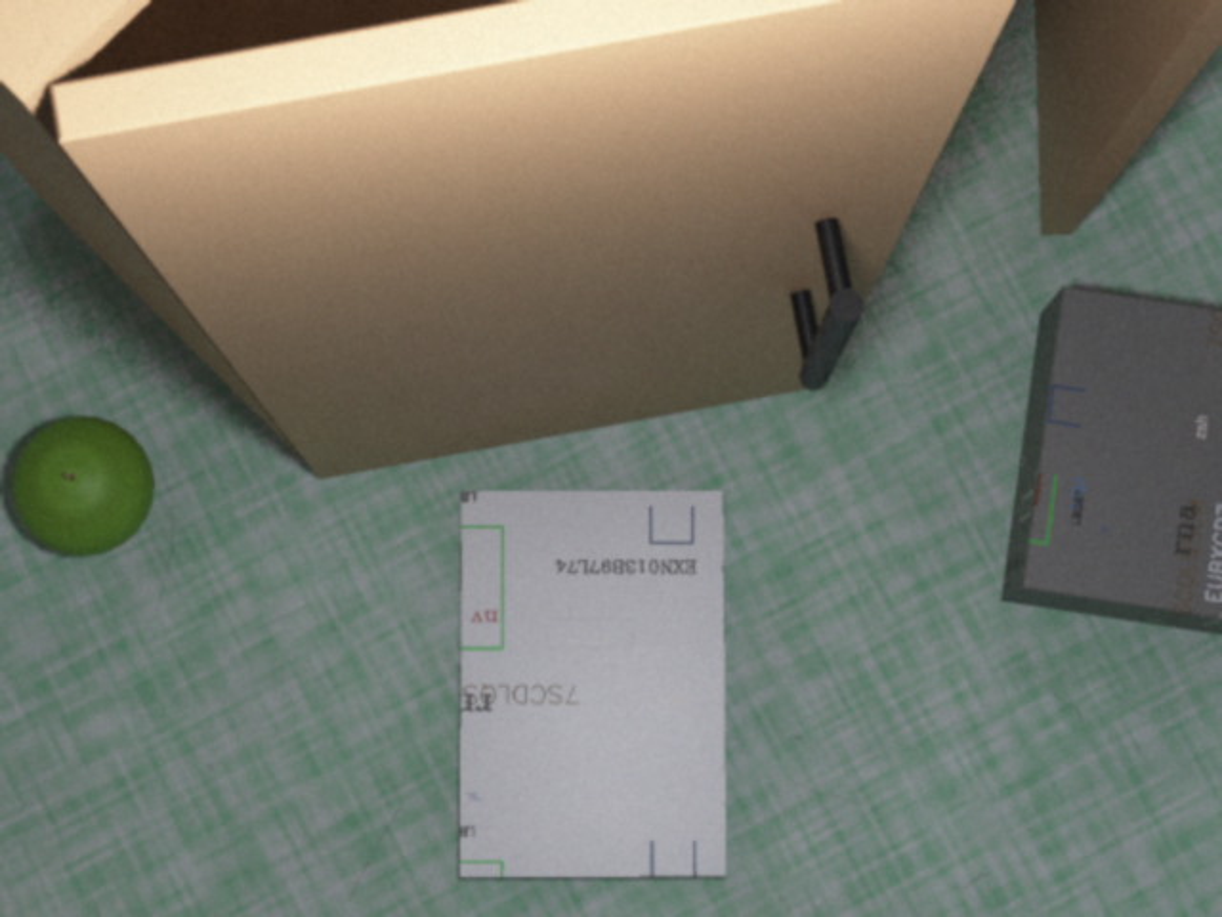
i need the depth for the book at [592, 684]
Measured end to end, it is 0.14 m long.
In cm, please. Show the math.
Physical span = 14.0 cm (your figure)
Edges: (592, 491), (592, 875)
Span in pixels = 875 - 491 = 384 px
Focal length: about 2930 px
Distance = focal length * physical span / span in pixels = 2930 * 14.0 / 384 = 106.8 cm
